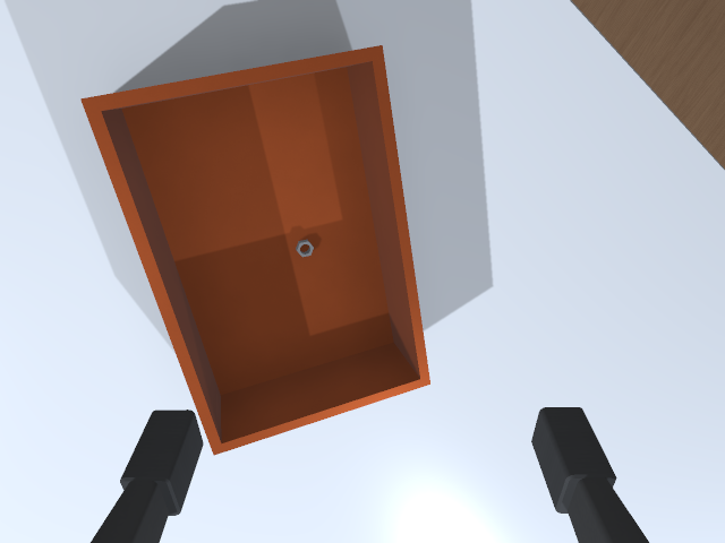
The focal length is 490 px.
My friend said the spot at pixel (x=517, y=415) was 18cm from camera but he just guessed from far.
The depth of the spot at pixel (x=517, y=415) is 42cm.
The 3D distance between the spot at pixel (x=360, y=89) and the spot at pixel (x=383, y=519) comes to 35cm.
